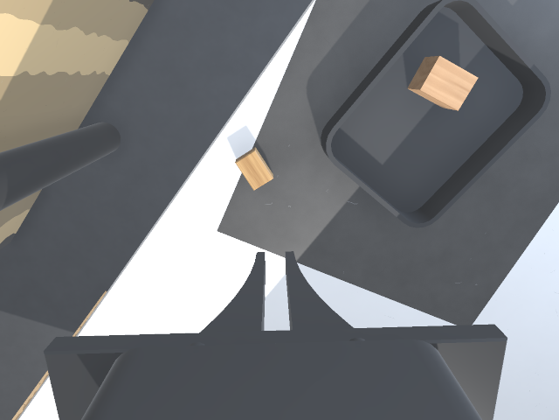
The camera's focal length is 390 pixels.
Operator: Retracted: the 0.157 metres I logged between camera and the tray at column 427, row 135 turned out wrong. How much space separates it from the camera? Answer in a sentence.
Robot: The depth is 0.445 metres.
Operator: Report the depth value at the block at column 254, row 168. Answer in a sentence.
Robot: That's 0.433 metres.
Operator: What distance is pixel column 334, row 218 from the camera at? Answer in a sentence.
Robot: Pixel column 334, row 218 sits about 0.478 metres away.
